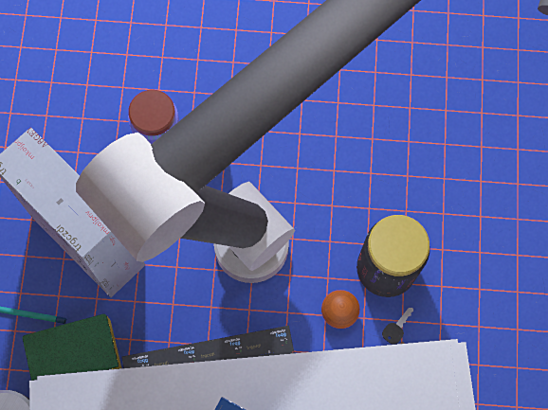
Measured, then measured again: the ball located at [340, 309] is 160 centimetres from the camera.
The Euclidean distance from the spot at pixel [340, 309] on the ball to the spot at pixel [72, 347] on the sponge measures 42.7 centimetres.
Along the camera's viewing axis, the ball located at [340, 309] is 160 centimetres out.
